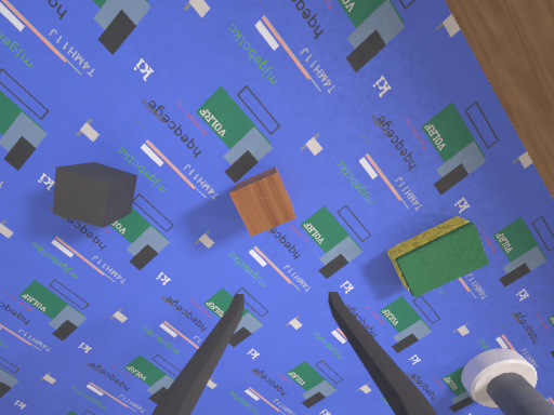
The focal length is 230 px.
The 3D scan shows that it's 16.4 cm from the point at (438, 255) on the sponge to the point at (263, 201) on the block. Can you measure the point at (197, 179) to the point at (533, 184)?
A string stretched from the point at (197, 179) to the point at (533, 184) would measure 30.2 cm.
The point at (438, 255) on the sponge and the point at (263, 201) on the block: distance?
The vector from the point at (438, 255) on the sponge to the point at (263, 201) on the block has a length of 16.4 cm.
